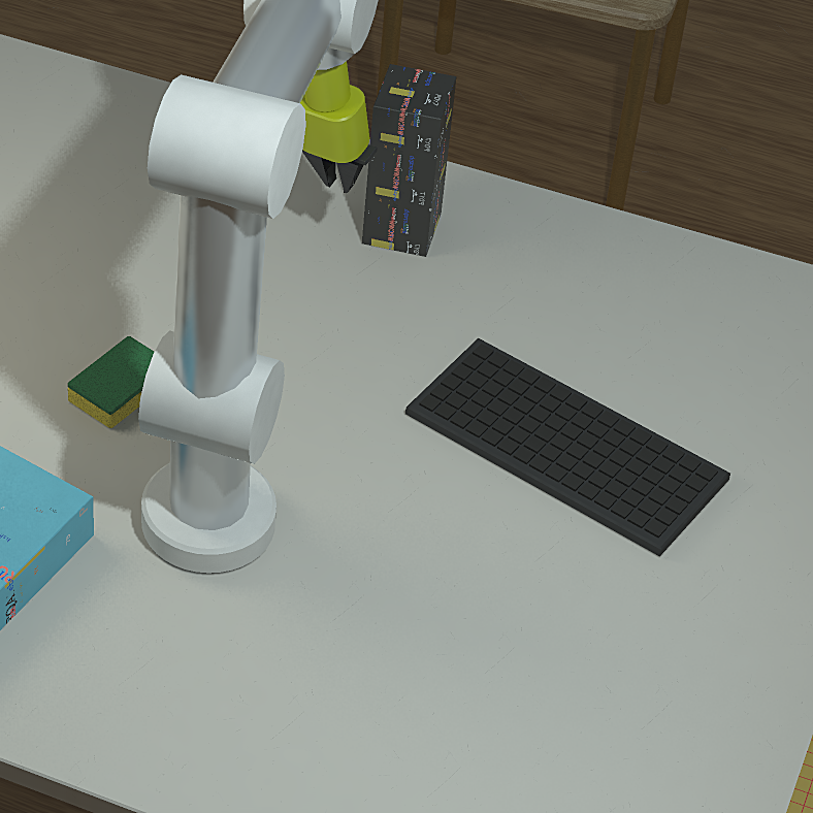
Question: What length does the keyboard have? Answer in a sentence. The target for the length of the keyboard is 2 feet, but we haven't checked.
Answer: It's 1 foot long.

